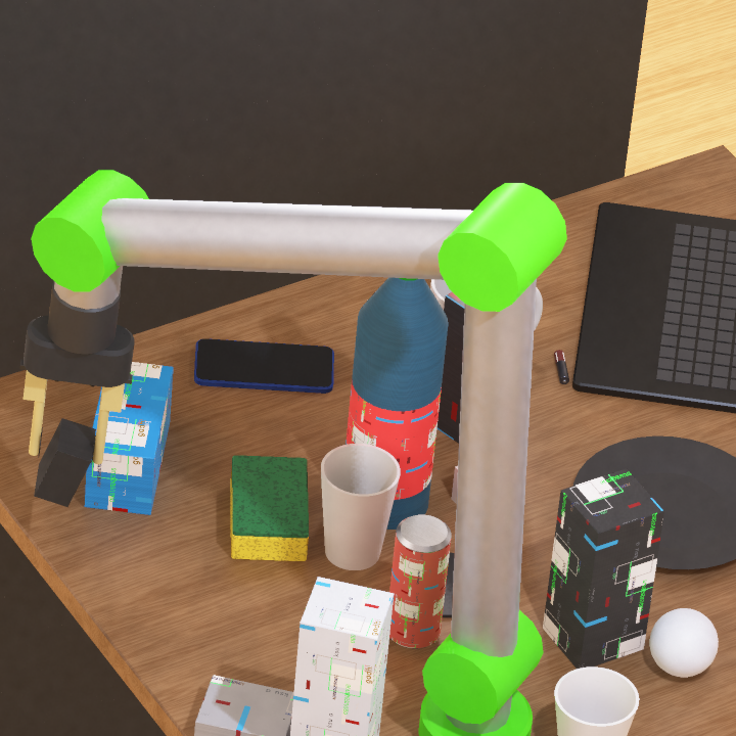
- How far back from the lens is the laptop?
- Roughly 5.21 m
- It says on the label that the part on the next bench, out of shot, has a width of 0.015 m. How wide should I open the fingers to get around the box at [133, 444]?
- Roughly 0.06 m
